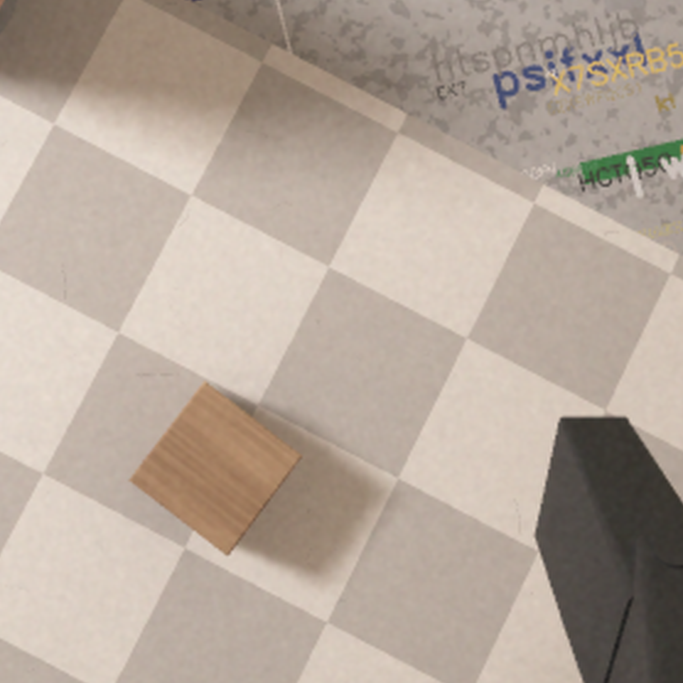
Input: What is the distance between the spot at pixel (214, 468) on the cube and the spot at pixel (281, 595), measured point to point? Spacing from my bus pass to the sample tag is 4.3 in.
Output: Approx. 2.4 in
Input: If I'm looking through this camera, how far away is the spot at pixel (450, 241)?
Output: Approx. 14.3 in
